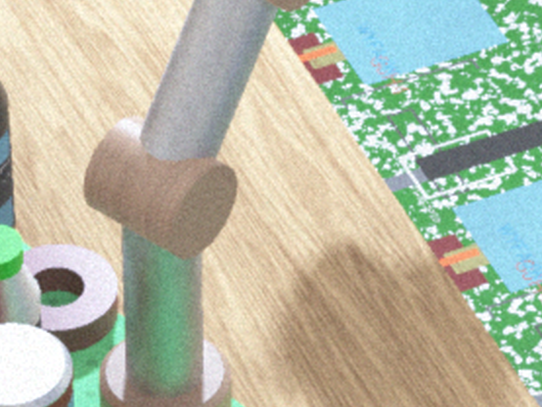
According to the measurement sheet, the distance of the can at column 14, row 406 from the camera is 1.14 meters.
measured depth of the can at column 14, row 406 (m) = 1.14
